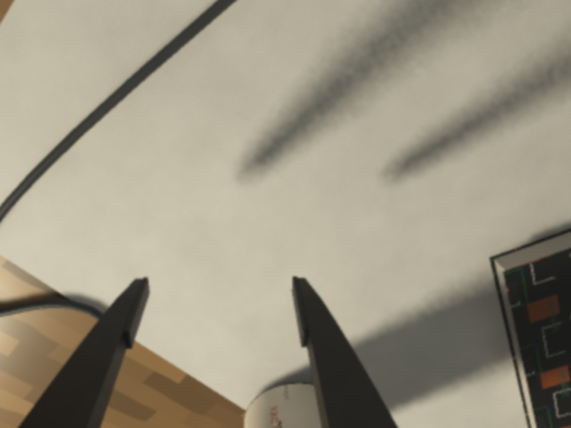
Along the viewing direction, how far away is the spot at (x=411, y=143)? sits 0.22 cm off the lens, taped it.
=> That 0.22 cm doesn't fit this picture. I'd estimate 21.2 cm.
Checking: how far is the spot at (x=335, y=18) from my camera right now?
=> 18.6 cm
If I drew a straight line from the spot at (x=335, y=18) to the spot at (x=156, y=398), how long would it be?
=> 24 cm
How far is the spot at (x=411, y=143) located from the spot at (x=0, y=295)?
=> 23.2 cm
